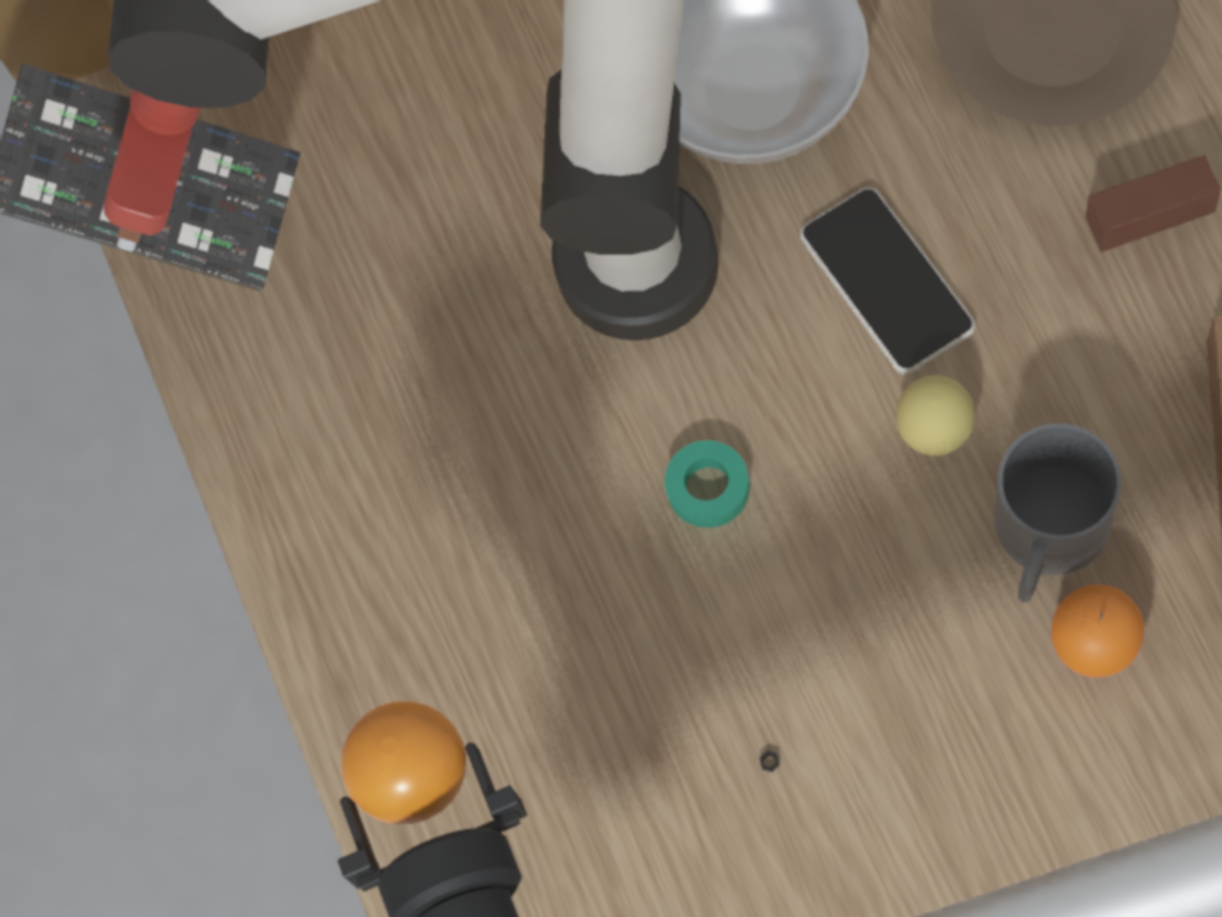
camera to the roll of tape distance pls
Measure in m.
1.76 m.
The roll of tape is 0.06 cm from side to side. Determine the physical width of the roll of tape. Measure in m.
Roughly 0.06 m. The 0.06 cm figure must have the wrong number or unit.
